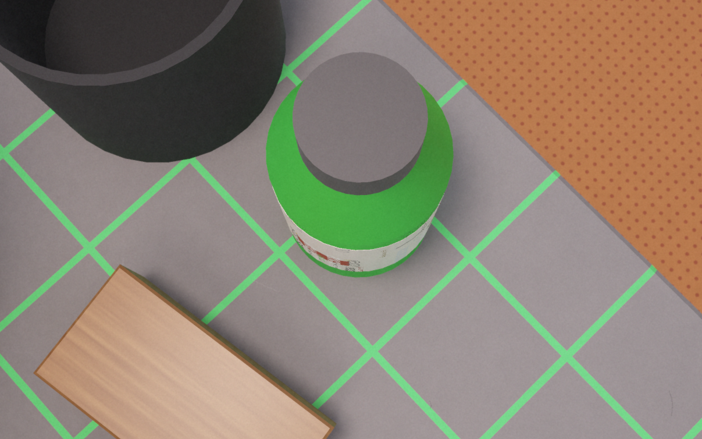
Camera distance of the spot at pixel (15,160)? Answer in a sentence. Relative to the camera, the spot at pixel (15,160) sits at a depth of 0.295 metres.
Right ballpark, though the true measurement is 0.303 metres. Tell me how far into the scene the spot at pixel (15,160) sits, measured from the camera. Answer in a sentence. The spot at pixel (15,160) sits 0.303 metres from the camera.
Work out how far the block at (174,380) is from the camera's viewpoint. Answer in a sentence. Along the camera's viewing axis, the block at (174,380) is 0.257 metres out.
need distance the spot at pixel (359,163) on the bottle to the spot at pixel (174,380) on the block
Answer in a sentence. The distance from the spot at pixel (359,163) on the bottle to the spot at pixel (174,380) on the block is 0.098 metres.
